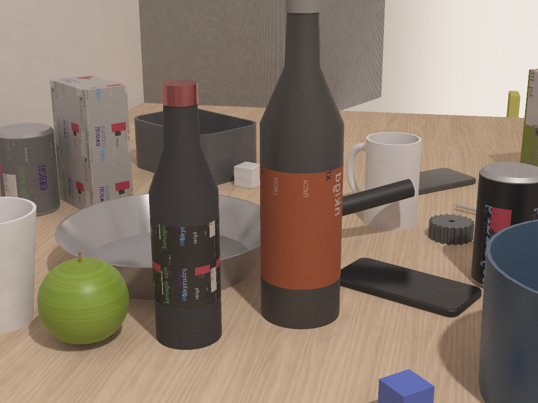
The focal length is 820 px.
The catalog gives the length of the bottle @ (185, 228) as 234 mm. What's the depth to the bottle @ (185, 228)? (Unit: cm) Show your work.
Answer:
Real size = 23.4 cm (given)
Opposite edges: (178, 80), (190, 349)
Size in pixels = √((190 − 178)² + (349 − 80)²) = 269 px
Depth = focal length × real size / size in pixels = 820 × 23.4 / 269 = 71.3 cm
